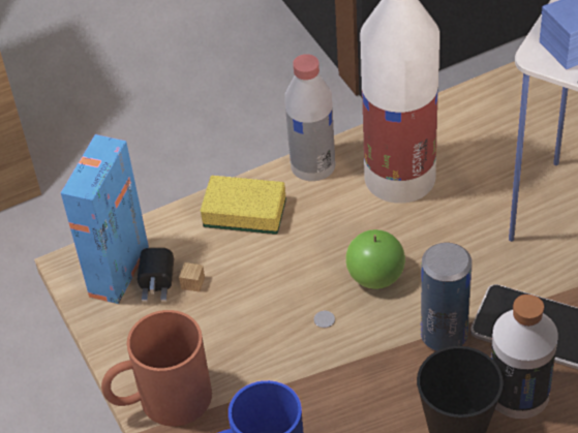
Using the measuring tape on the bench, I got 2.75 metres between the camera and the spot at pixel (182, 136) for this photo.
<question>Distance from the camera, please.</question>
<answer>2.75 metres.</answer>
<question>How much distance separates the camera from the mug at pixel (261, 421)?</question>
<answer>About 1.48 metres.</answer>
